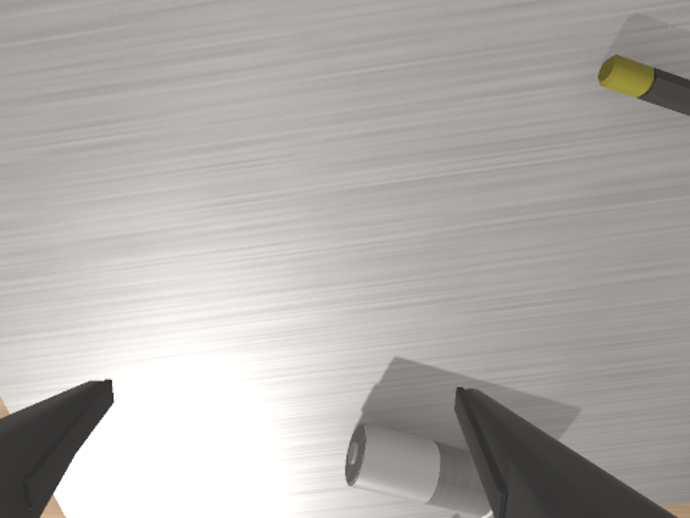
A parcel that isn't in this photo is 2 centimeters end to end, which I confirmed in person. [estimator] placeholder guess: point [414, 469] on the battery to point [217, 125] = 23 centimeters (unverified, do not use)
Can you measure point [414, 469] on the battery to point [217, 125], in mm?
I'd say 124 millimetres.

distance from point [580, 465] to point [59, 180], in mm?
Looks like 142 millimetres.

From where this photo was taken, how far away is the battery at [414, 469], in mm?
Estimated at 177 millimetres.

